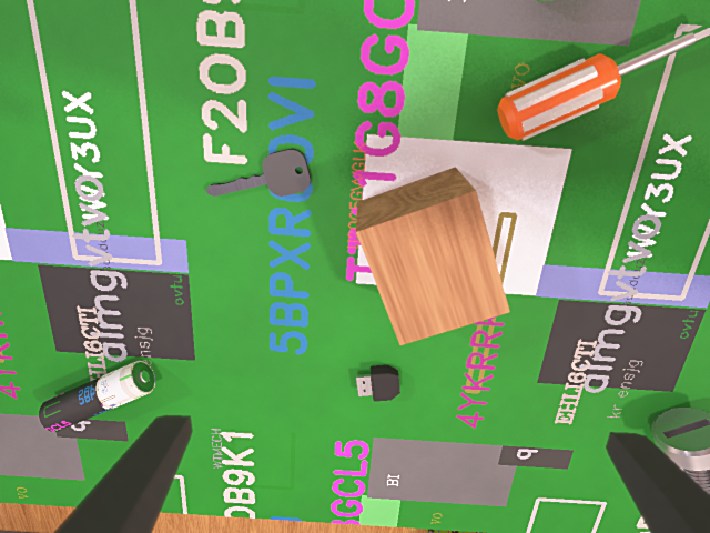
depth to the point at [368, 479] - 333 mm
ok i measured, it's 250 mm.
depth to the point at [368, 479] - 250 mm
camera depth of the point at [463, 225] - 156 mm
